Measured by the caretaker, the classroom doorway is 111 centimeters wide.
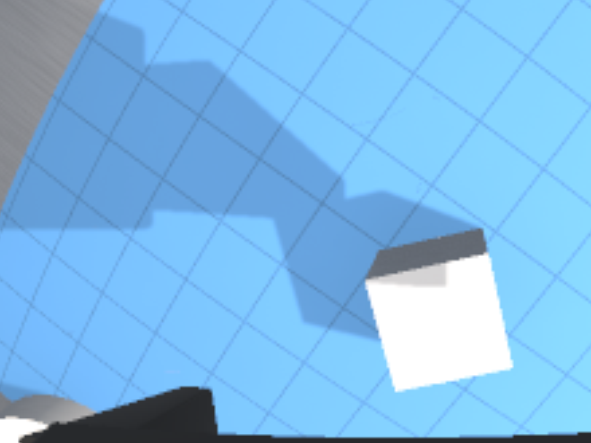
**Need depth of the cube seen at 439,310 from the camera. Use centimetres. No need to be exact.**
19 centimeters.

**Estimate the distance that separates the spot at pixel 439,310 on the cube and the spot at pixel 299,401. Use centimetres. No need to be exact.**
9 centimeters.

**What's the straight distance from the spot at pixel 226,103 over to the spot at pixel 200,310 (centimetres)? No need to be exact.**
8 centimeters.

